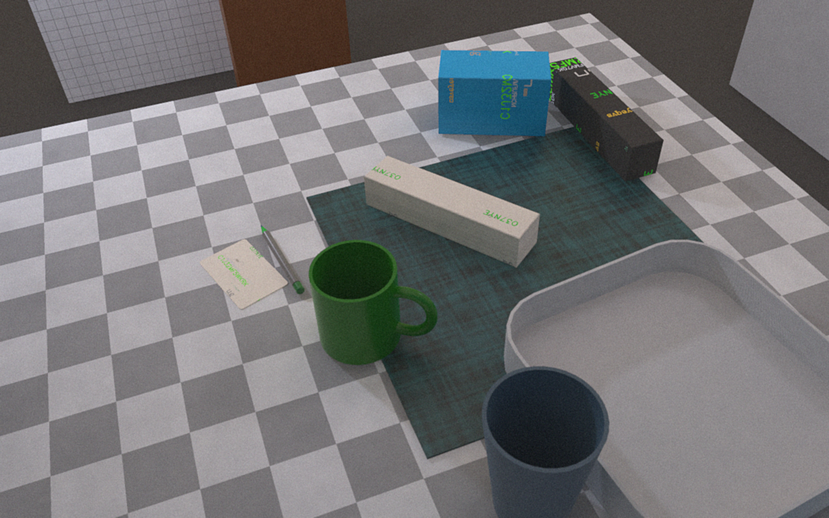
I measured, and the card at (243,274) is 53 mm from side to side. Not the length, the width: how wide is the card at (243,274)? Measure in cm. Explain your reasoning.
Physical span = 5.3 cm (from the question)
So the width is 5.3 cm.
